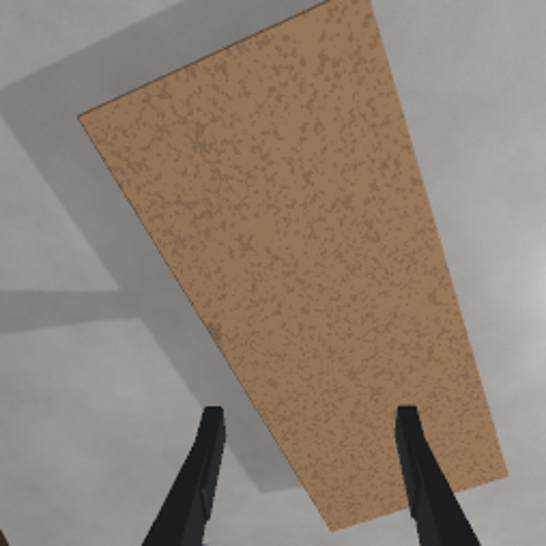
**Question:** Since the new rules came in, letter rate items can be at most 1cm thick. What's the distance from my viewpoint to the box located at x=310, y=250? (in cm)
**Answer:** 18.9cm.

